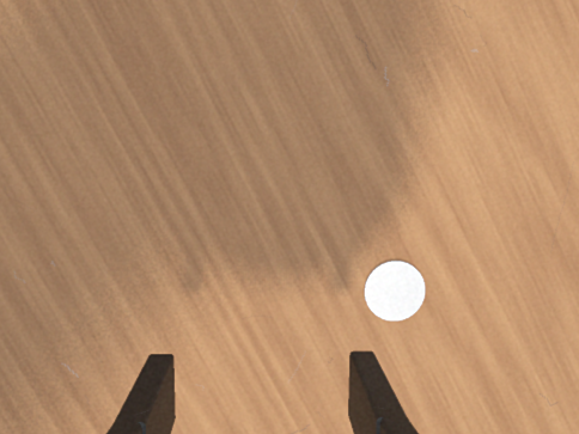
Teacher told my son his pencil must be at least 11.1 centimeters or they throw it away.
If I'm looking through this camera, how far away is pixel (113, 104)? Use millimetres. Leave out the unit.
185
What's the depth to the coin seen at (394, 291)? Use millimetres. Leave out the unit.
197
